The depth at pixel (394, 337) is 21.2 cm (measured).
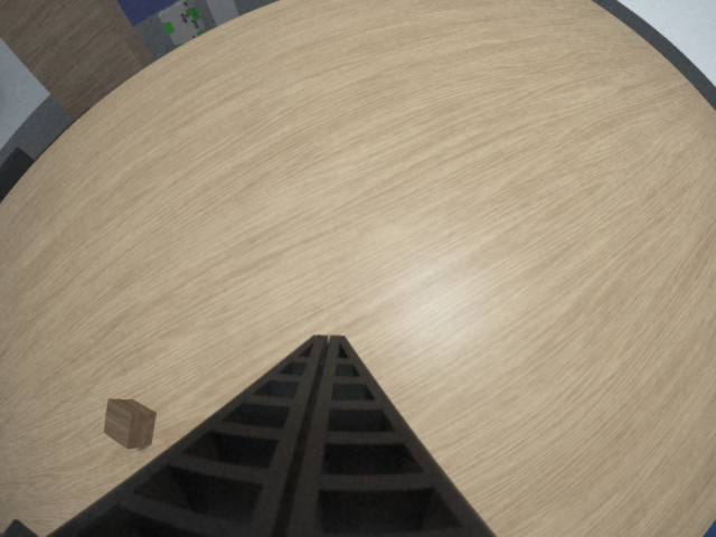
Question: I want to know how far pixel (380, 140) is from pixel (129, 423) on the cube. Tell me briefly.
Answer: 31.6 cm

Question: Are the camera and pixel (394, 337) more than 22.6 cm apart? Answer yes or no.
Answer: No

